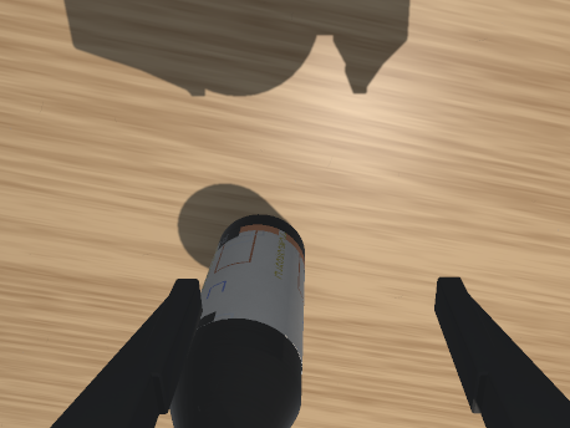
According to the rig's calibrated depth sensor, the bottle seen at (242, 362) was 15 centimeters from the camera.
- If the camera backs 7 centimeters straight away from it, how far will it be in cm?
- 22 centimeters
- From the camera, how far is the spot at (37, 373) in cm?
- approximately 29 centimeters
